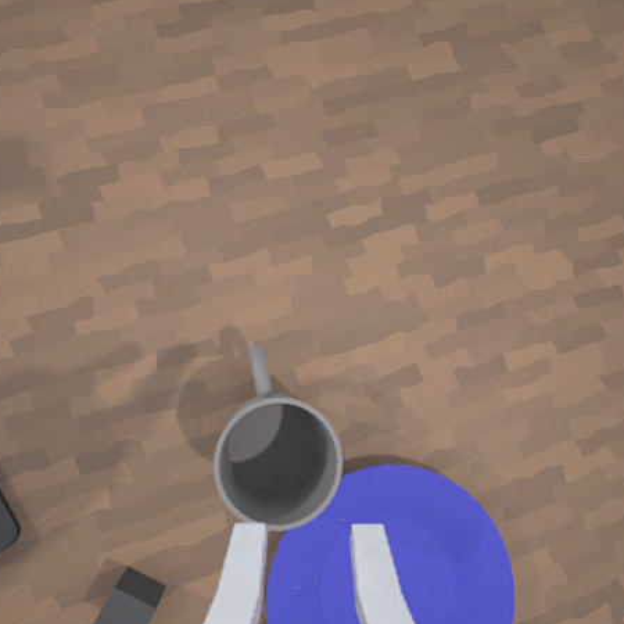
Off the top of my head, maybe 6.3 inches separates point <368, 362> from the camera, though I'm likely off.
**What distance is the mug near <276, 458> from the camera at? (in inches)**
~12.2 inches

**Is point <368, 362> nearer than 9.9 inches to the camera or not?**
no

